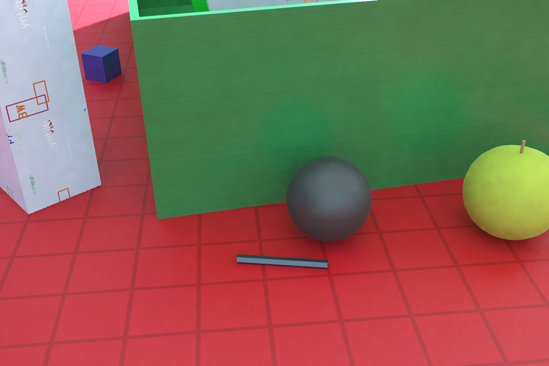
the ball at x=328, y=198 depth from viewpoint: 475 millimetres.
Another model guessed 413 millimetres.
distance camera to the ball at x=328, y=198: 475 millimetres.
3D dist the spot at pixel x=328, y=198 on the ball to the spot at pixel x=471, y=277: 119 millimetres.
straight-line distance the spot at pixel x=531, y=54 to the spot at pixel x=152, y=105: 314 millimetres.
